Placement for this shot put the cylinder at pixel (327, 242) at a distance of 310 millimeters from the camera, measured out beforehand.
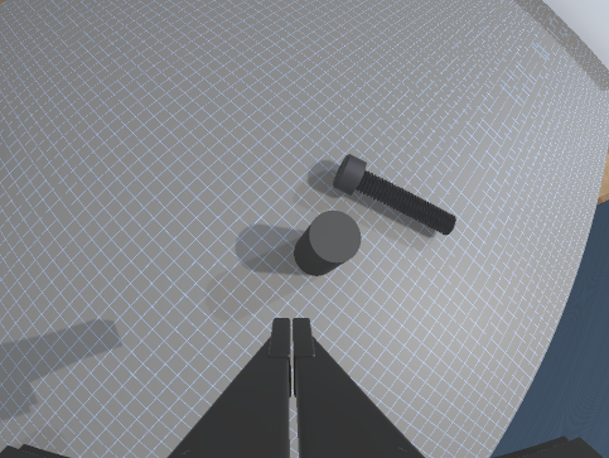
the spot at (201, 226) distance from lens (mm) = 362
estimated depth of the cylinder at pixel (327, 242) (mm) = 310
